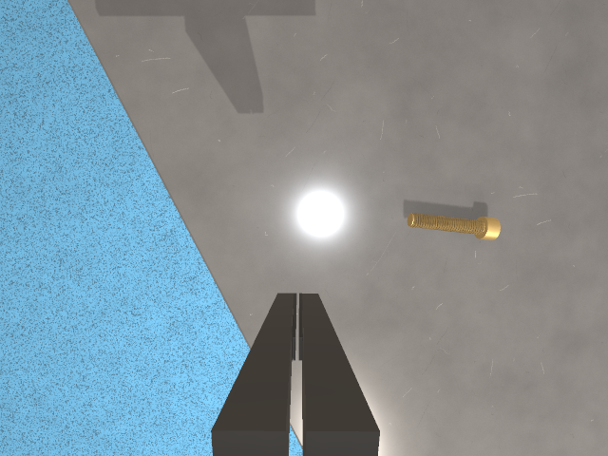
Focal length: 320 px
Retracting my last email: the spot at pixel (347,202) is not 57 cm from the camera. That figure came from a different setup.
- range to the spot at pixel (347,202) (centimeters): 26
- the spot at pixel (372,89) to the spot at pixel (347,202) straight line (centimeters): 9
